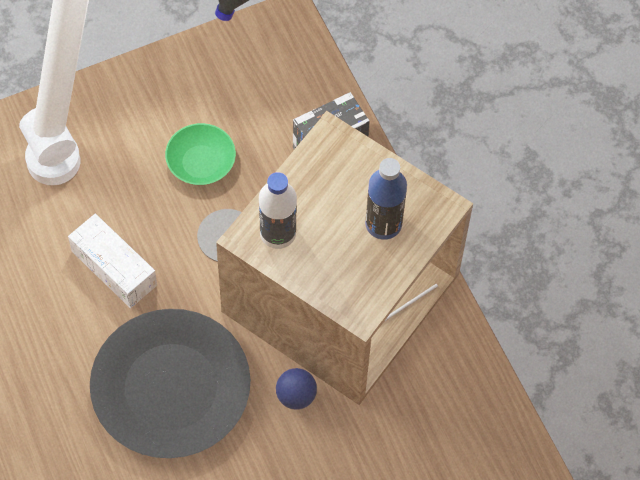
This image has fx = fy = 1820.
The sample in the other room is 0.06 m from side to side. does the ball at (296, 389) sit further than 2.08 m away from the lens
yes
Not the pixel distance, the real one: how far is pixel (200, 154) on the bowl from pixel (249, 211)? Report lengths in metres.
about 0.36 m
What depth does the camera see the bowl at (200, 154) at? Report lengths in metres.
about 3.15 m
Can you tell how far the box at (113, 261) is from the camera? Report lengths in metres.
about 2.99 m
